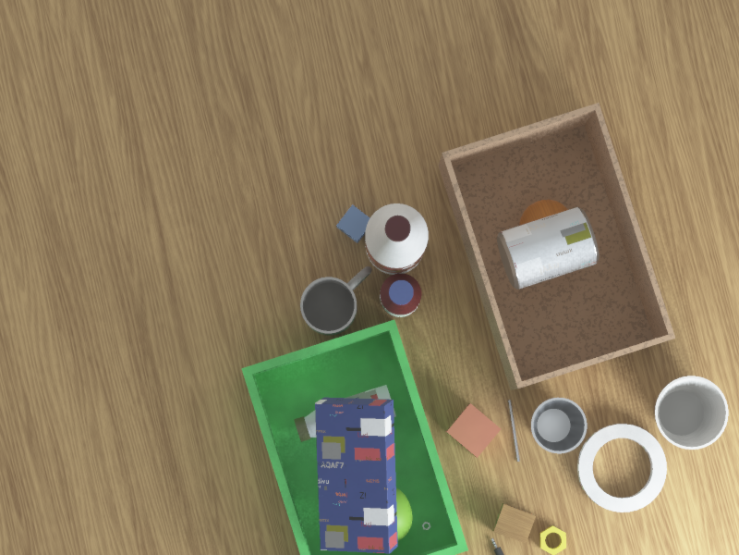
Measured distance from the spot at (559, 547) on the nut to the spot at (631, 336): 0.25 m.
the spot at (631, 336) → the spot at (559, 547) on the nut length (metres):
0.25
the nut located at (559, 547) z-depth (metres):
3
